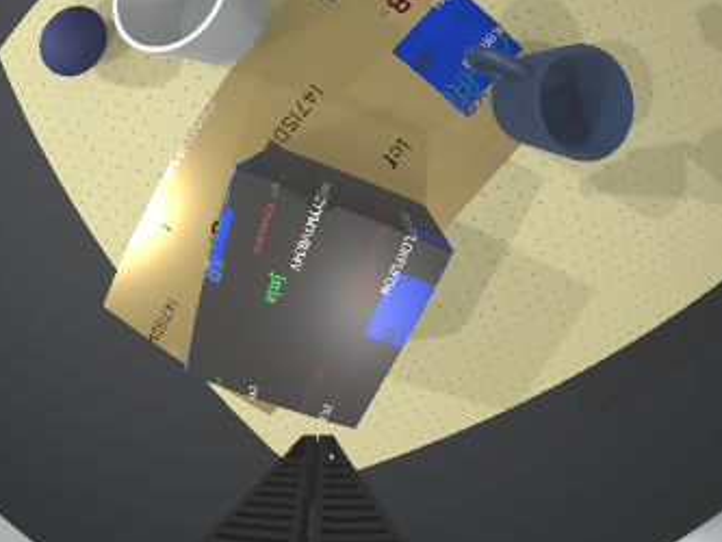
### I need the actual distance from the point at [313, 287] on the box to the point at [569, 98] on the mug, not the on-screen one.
Approximately 23.9 centimeters

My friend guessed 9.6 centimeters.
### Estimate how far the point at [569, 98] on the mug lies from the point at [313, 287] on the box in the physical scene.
Approximately 23.9 centimeters

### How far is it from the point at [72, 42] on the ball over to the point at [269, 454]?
Approximately 156.7 centimeters

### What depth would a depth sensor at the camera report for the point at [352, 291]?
Approximately 21.6 centimeters

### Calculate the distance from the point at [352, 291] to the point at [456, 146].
Approximately 14.4 centimeters

